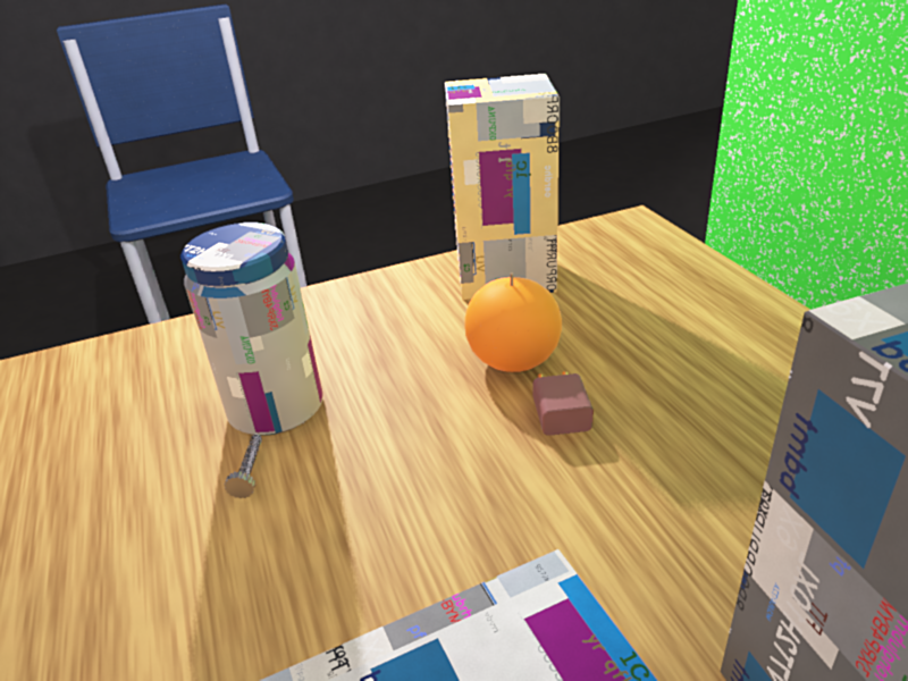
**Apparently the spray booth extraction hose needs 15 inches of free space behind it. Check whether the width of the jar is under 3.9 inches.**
Yep.

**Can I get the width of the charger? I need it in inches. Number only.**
1.4

